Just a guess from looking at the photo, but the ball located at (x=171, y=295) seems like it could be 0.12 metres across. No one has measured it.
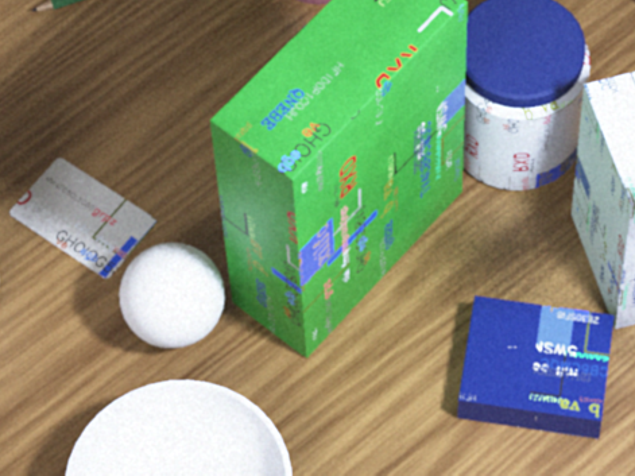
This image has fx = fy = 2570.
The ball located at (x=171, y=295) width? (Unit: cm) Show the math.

Depth: about 161.3 cm
Edge pixels: (120, 295), (223, 295)
Span in the image = 223 - 120 = 103 px
Actual span = depth * span in the image / focal length = 161.3 * 103 / 2570 = 6.5 cm
